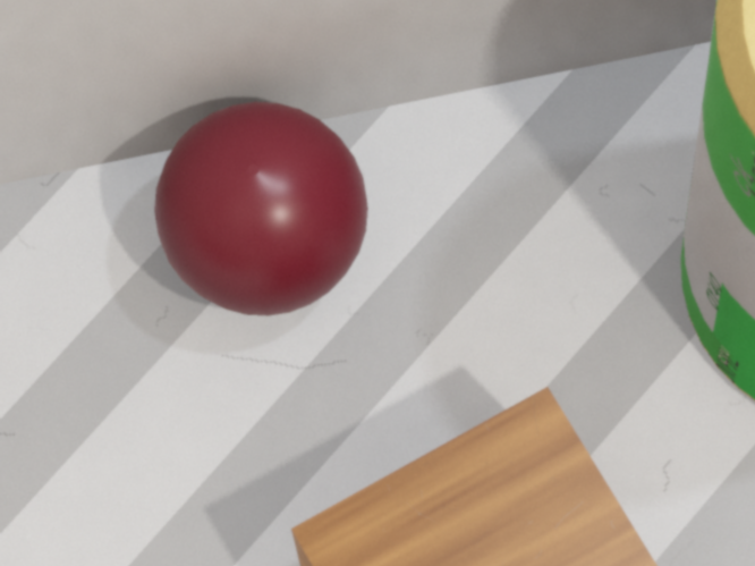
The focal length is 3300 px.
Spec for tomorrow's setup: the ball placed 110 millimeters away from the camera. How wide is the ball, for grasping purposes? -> 39 millimeters.
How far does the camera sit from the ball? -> 599 millimeters.
